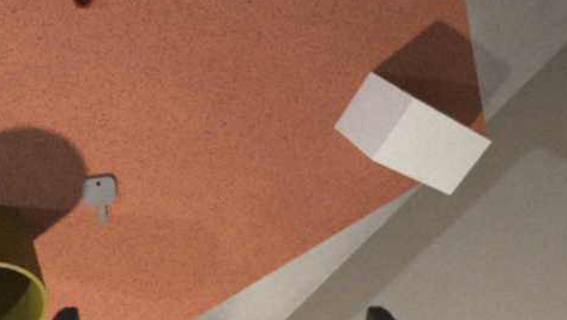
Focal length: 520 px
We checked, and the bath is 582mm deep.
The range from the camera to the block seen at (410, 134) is 420mm.
